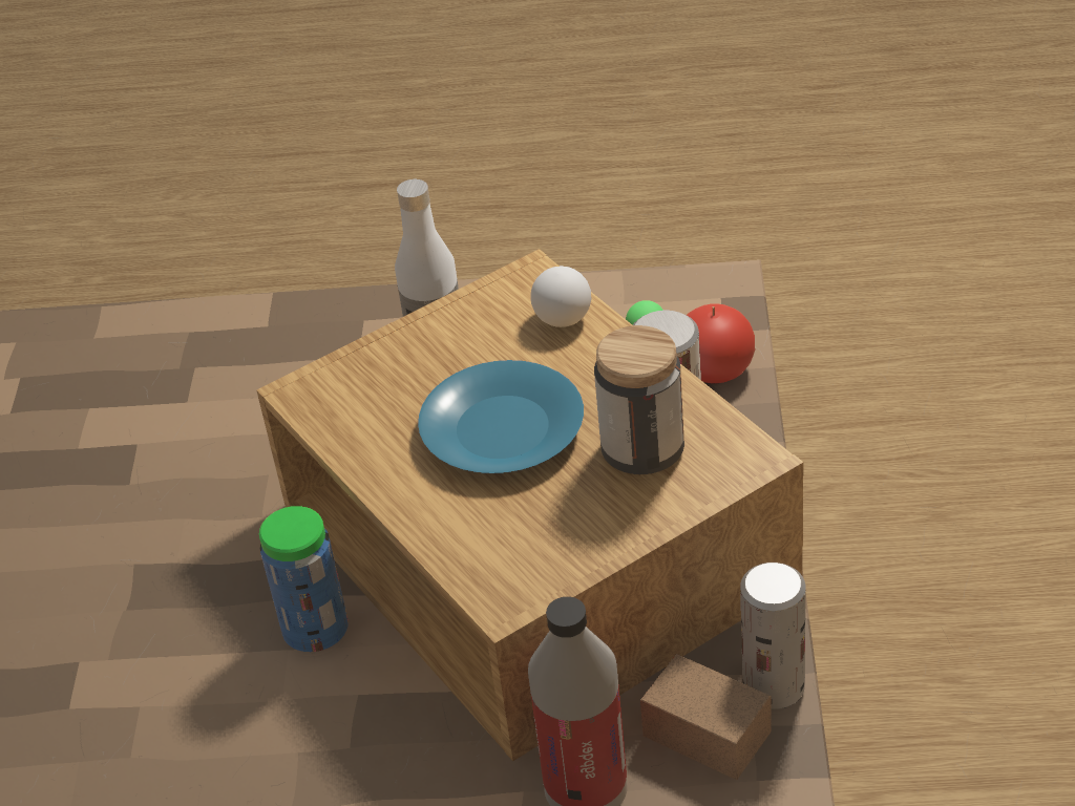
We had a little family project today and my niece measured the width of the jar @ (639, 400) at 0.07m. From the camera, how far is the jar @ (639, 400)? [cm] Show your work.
Actual size = 7.0 cm (from the question)
Opposite edges: (597, 401), (681, 397)
Size in pixels = sqrt((681 - 597)^2 + (401 - 397)^2) = 84 px
Focal length: about 1930 px
Distance from the camera = focal length * actual size / size in pixels = 1930 * 7.0 / 84 = 160.8 cm
